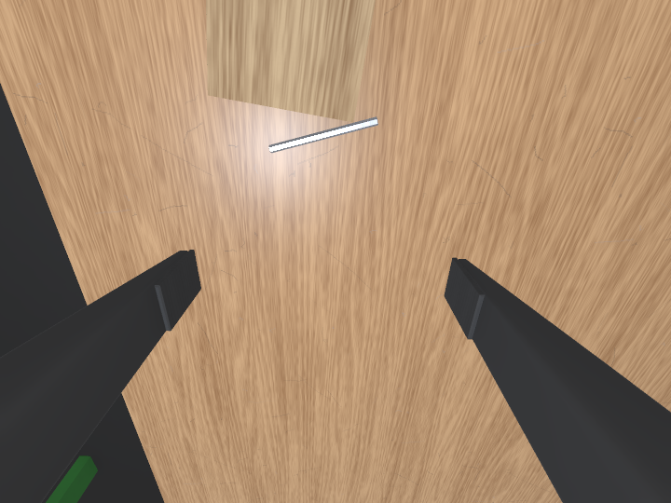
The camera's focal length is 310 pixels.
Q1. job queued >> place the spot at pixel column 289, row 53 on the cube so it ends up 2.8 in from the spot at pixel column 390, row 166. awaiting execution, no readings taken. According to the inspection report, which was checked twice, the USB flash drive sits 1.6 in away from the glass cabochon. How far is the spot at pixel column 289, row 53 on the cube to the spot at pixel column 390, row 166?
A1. Straight line: 3.8 in.

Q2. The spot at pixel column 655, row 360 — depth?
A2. Looks like 10.4 in.

